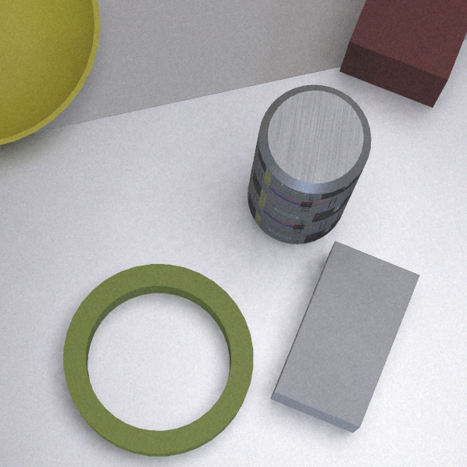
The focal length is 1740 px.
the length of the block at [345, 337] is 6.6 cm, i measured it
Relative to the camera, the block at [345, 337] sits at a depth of 66.5 cm.
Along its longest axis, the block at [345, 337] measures 6.6 cm.
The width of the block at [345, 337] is 3.5 cm.
